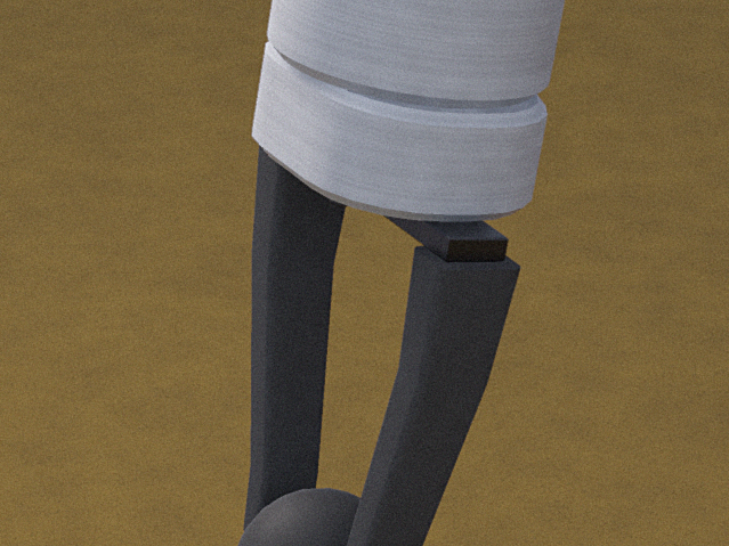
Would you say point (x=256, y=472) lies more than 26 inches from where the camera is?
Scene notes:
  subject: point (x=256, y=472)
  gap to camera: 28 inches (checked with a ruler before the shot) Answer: Yes.
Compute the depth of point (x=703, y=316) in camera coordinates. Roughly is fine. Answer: Roughly 109 inches.
